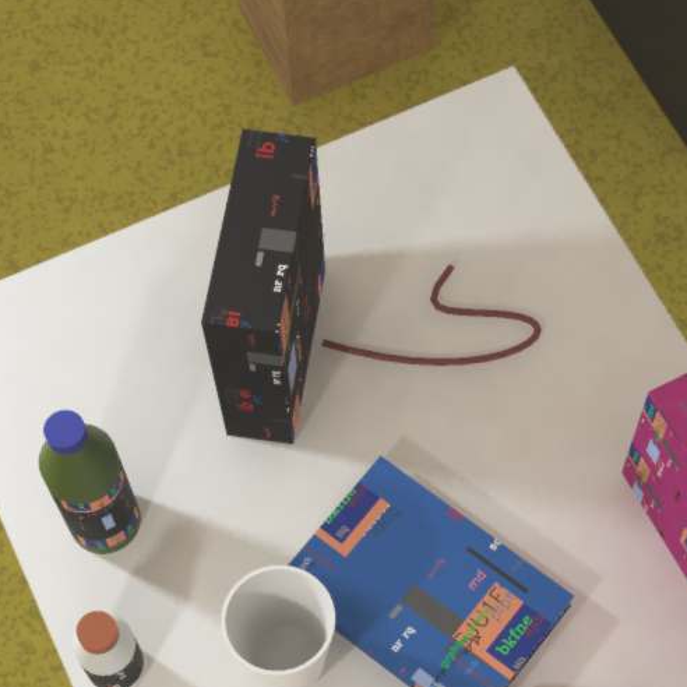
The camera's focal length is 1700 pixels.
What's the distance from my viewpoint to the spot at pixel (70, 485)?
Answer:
I'd estimate 1.3 m.
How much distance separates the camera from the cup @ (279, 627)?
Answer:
1.3 m from the camera.
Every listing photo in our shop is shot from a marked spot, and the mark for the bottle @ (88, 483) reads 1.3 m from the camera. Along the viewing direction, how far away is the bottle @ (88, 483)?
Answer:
1.3 m, going by the figure you gave.
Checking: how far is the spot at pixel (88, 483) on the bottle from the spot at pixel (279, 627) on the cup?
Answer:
0.2 m
